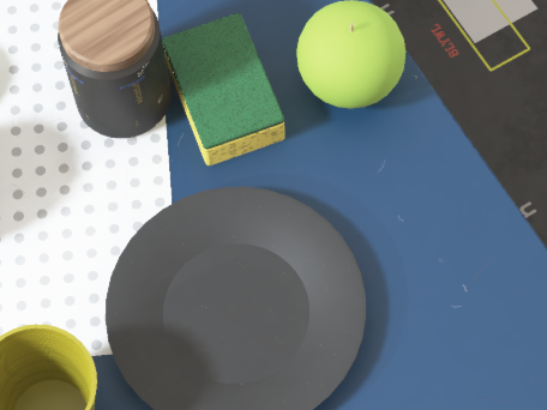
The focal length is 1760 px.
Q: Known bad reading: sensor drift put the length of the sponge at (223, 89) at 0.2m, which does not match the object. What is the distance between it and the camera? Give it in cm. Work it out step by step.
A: Physical size ~ 10.5 cm
Edge pixels: (200, 26), (249, 151)
Size in the image = sqrt((249 - 200)**2 + (151 - 26)**2) = 134 px
Depth = focal length * physical size / size in the image = 1760 * 10.5 / 134 = 137.9 cm
